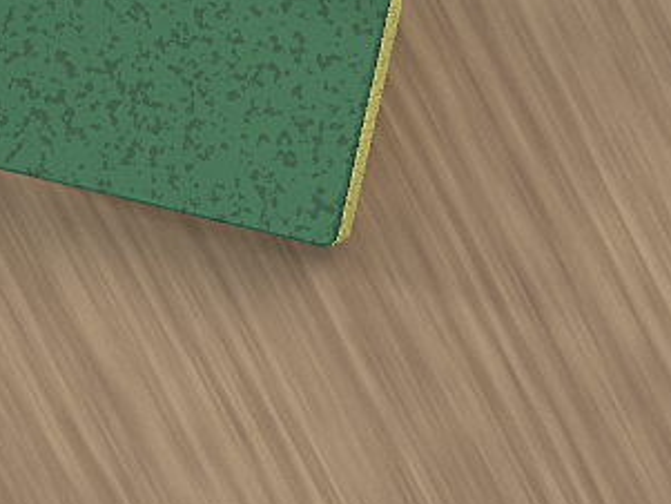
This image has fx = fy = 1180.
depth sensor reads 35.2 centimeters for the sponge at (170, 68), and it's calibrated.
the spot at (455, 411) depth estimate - 37.5 centimeters
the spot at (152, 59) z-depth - 35.3 centimeters
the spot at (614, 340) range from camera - 36.6 centimeters
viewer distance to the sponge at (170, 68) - 35.2 centimeters
